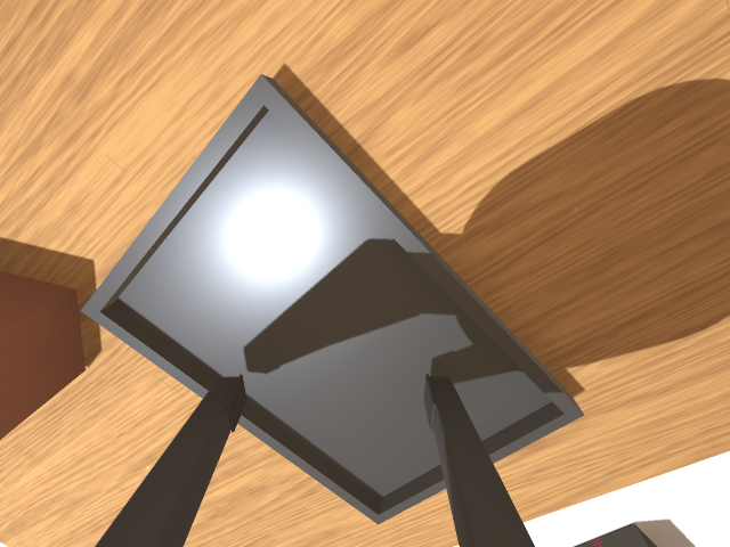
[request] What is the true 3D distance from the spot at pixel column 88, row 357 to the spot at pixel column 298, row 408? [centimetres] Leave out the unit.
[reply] 8.8
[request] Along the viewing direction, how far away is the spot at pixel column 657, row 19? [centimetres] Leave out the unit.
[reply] 8.5
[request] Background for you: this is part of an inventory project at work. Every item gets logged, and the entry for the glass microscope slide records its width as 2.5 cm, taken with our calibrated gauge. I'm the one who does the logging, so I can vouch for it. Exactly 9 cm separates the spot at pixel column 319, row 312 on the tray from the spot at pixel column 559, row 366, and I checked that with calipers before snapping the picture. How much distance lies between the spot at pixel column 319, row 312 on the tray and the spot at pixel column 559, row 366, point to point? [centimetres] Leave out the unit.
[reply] 9
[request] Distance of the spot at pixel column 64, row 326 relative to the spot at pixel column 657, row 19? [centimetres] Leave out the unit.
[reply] 20.2
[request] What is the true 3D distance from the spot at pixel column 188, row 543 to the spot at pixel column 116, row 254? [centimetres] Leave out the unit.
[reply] 16.9
